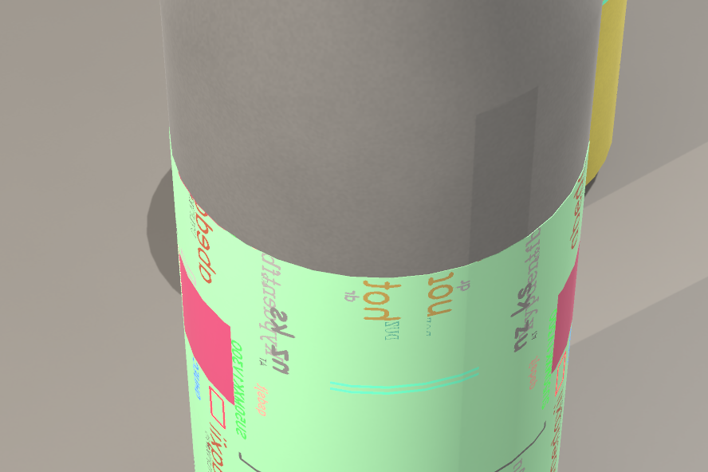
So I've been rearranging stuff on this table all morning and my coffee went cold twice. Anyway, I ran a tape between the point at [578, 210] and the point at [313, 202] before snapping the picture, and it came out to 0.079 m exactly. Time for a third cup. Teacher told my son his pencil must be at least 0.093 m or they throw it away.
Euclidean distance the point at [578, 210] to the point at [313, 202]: 0.079 m
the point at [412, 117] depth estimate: 0.519 m
